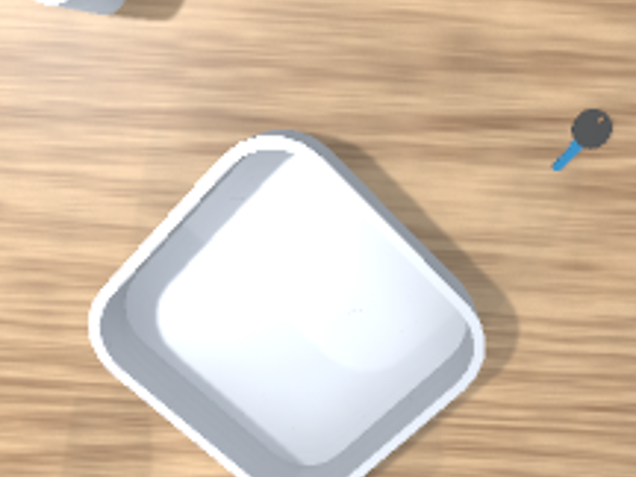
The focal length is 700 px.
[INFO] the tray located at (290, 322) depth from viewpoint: 45 centimetres
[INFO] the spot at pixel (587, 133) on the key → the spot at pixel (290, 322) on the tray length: 21.4 centimetres
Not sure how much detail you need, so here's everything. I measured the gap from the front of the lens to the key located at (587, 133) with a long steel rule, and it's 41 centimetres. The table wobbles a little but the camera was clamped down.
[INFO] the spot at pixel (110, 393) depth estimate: 48.3 centimetres
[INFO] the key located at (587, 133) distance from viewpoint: 41 centimetres
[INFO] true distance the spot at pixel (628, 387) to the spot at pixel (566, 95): 19.5 centimetres
